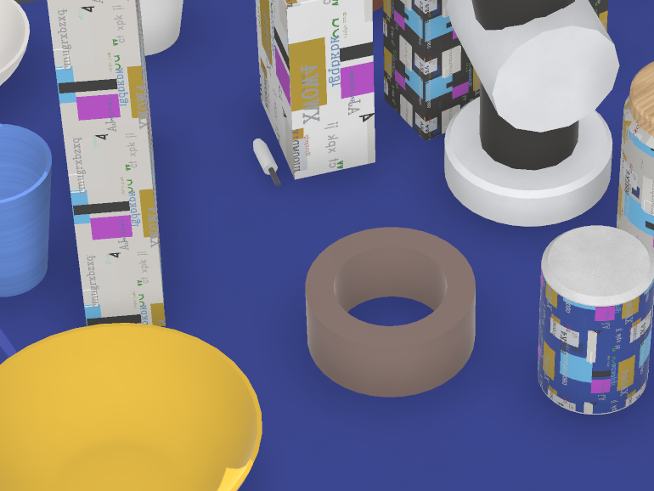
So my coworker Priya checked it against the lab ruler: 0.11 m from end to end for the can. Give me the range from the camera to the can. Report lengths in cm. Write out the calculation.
Physical span = 11.0 cm, as given
Edges: (592, 414), (600, 225)
Span in pixels = sqrt((600 - 592)**2 + (414 - 225)**2) = 189 px
Focal length ~ 2770 px
Distance from the camera = focal length * physical span / span in pixels = 2770 * 11.0 / 189 = 161.2 cm
